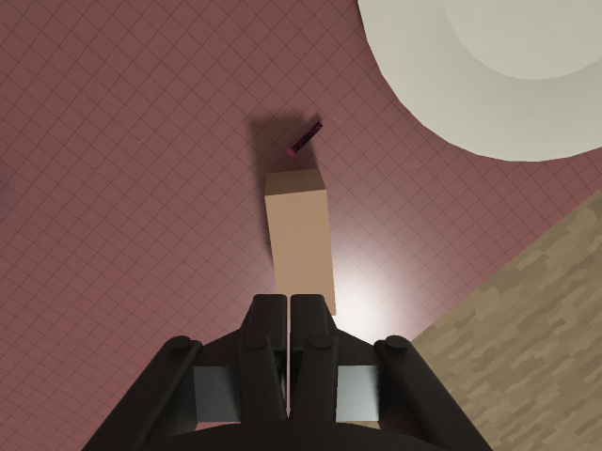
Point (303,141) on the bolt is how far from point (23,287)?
256 millimetres
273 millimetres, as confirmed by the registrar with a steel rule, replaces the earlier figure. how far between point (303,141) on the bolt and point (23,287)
273 millimetres
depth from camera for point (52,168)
353 millimetres
